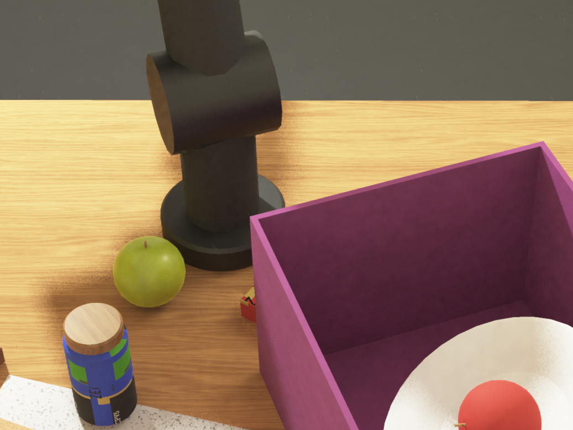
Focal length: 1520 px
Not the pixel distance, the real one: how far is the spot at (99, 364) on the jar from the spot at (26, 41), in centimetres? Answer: 198
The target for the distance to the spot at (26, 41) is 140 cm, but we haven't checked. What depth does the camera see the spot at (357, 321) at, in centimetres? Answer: 155
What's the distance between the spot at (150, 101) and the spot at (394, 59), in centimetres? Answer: 141
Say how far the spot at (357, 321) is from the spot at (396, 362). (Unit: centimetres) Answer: 6
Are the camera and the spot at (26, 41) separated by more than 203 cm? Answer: yes
